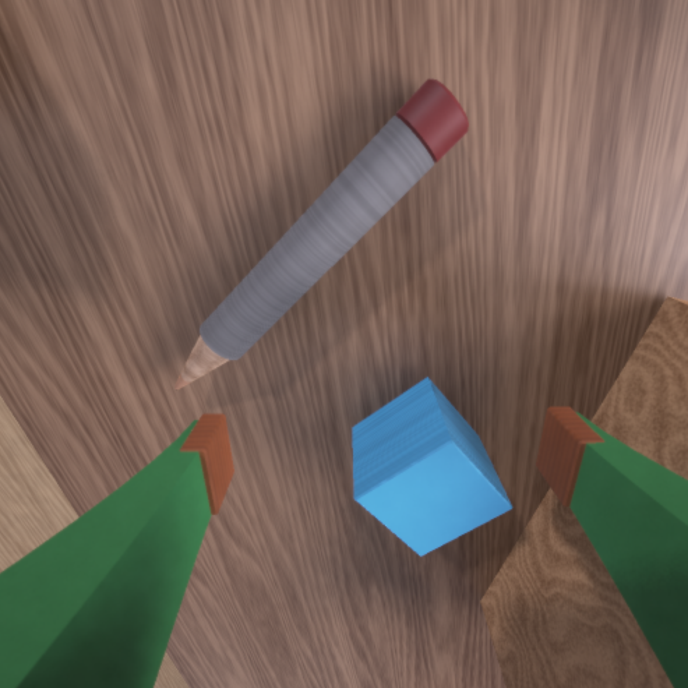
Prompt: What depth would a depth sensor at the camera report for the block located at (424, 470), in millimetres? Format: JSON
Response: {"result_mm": 124}

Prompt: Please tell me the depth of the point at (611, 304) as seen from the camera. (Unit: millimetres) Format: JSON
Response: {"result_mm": 140}

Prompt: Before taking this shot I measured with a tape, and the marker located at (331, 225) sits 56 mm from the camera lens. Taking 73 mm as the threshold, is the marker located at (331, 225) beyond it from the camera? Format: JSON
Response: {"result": false}

